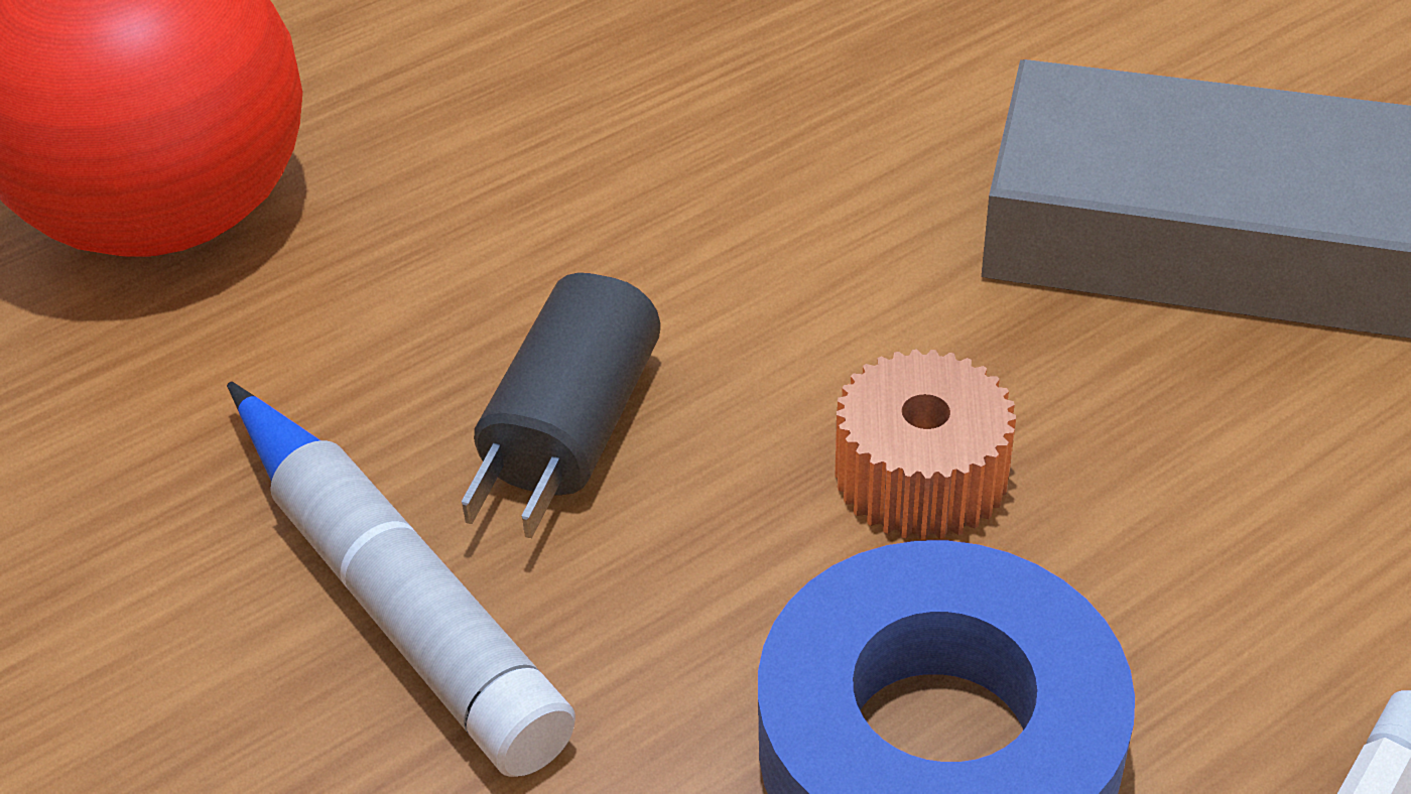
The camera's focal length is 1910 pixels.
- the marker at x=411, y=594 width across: 1.6 cm.
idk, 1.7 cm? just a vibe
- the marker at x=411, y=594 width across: 1.6 cm.
